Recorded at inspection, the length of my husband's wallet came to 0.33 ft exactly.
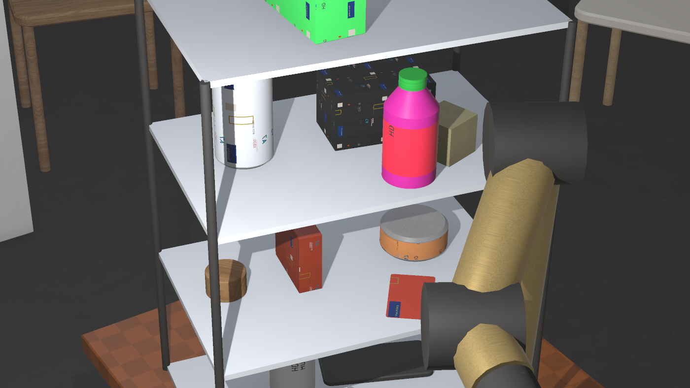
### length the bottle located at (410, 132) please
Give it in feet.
about 0.4 ft

